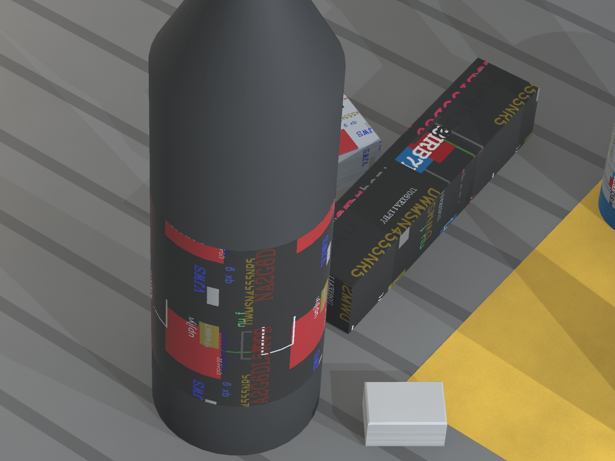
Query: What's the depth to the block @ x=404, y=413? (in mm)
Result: 1113
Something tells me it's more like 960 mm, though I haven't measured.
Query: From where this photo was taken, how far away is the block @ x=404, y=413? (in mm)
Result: 1113
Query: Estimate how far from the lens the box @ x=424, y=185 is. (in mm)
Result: 1194
